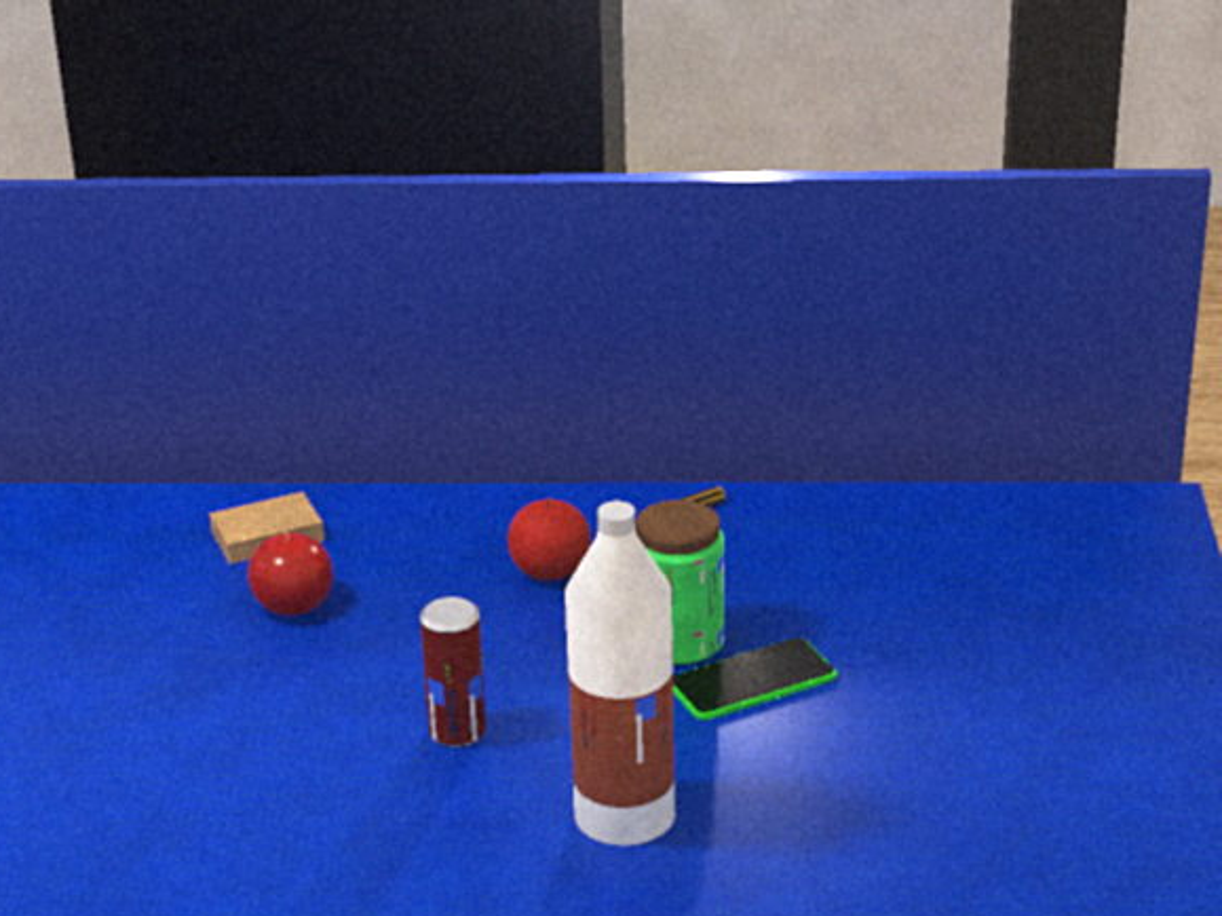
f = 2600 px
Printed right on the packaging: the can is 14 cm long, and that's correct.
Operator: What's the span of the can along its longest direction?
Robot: 14 cm
